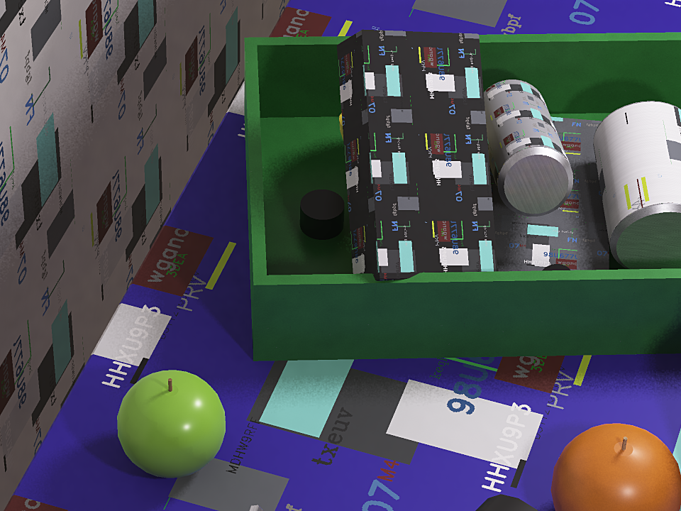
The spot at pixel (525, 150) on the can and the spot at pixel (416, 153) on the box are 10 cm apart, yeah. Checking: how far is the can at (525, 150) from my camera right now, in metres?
around 2.12 meters

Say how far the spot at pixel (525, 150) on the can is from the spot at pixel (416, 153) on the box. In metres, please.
0.1 meters

